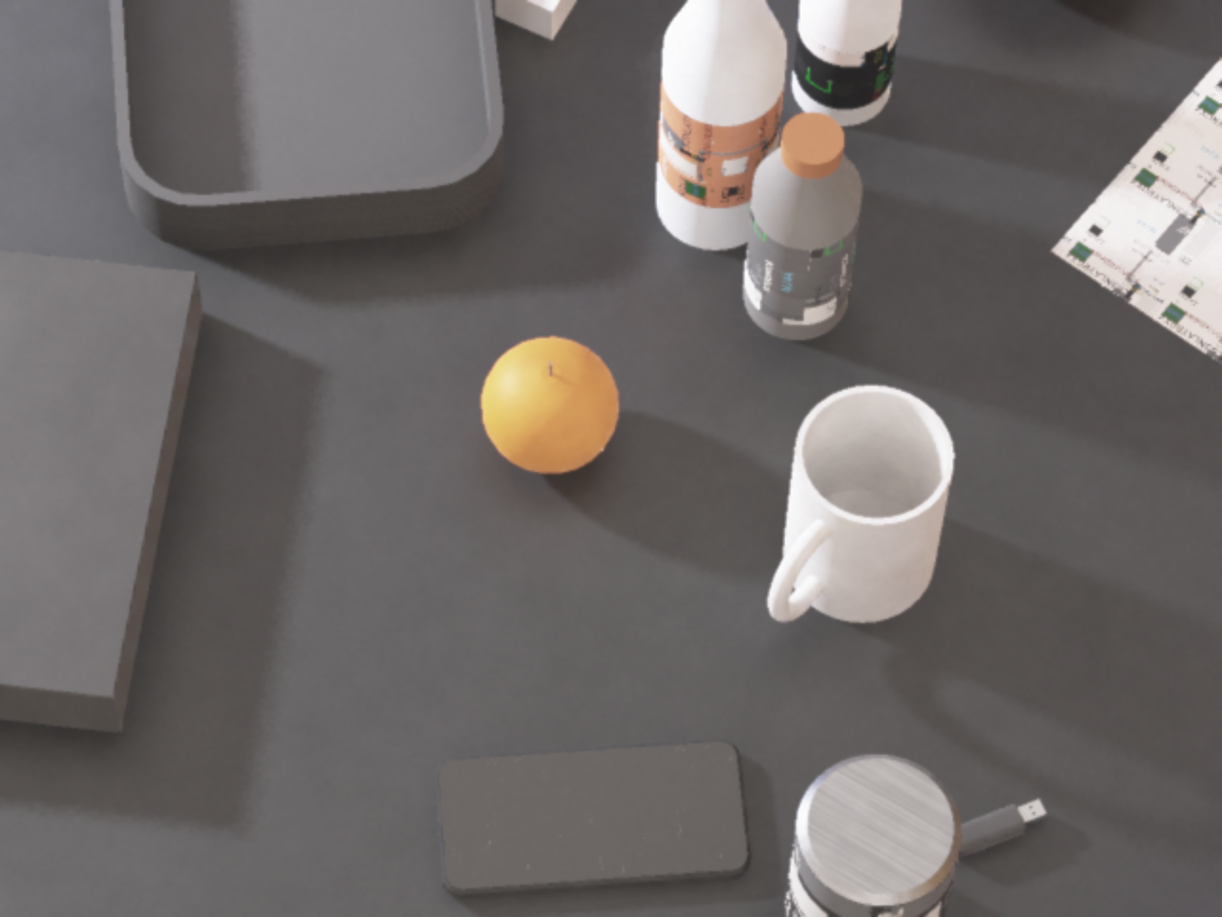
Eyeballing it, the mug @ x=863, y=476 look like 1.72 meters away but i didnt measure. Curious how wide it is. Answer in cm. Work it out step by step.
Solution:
Distance ~ 195.1 cm
Endpoints: (791, 496), (939, 523)
Span in the image = sqrt((939 - 791)**2 + (523 - 496)**2) = 150 px
Focal length ~ 4120 px
Actual span = distance * span in the image / focal length = 195.1 * 150 / 4120 = 7.1 cm
